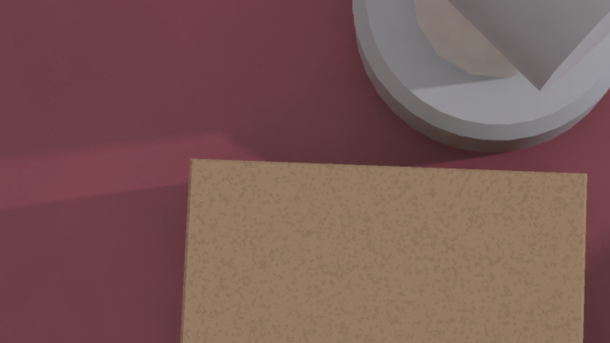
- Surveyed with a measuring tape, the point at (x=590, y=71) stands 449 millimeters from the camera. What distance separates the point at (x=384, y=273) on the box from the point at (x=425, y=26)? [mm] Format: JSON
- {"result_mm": 71}
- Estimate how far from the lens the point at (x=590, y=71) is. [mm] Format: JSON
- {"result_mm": 449}
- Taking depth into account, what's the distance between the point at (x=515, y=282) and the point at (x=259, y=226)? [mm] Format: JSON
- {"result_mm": 72}
